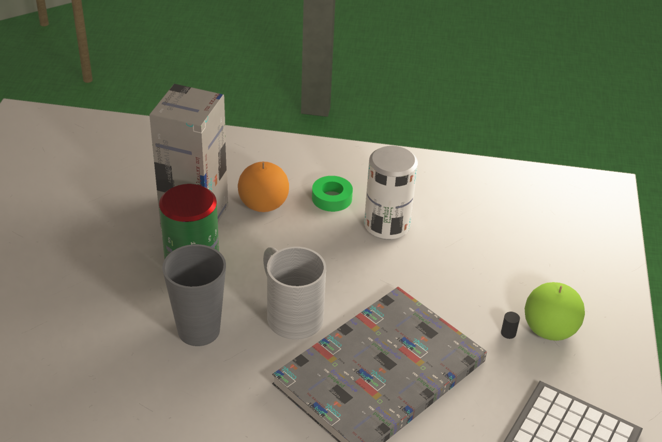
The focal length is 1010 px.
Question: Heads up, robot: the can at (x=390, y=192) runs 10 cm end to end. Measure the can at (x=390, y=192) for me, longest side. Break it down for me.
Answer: Real size = 10.0 cm (from the question)
No estimate is needed, so the answer is 10.0 cm.
